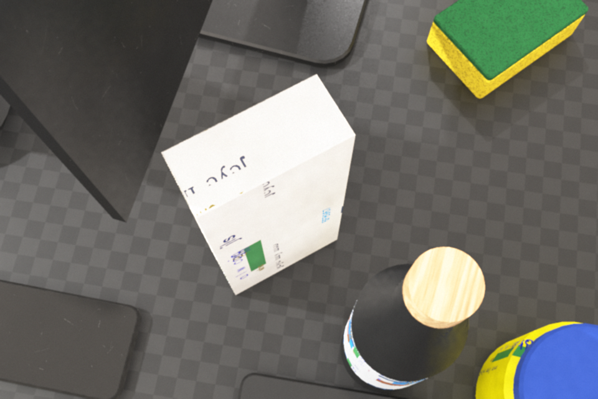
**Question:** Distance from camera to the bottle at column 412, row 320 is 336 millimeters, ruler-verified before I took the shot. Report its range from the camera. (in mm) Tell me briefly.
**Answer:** I'll go with the given 336 mm.

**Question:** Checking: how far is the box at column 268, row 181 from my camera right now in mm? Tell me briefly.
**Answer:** The depth is 377 mm.

